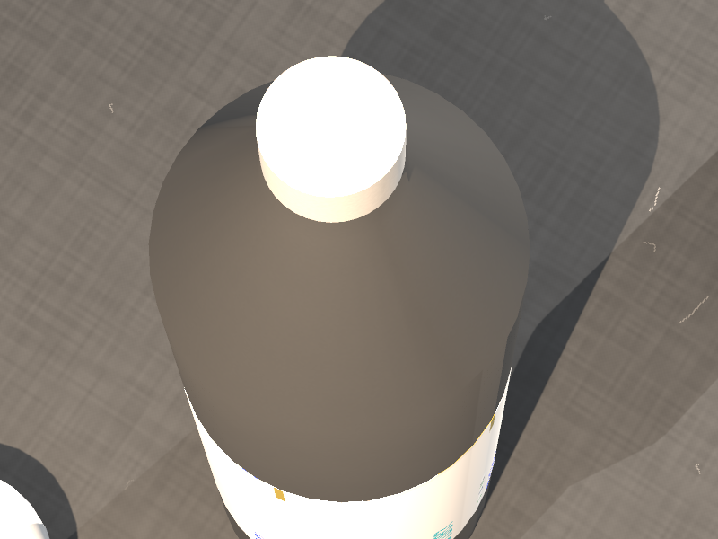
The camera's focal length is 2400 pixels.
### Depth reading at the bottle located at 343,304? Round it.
approximately 20 in

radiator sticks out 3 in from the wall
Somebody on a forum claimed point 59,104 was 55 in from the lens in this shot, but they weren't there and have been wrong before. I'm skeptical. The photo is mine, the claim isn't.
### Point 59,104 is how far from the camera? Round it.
approximately 32 in

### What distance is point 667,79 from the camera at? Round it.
approximately 32 in

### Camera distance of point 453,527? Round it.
approximately 28 in

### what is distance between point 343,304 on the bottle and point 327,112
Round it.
approximately 2 in

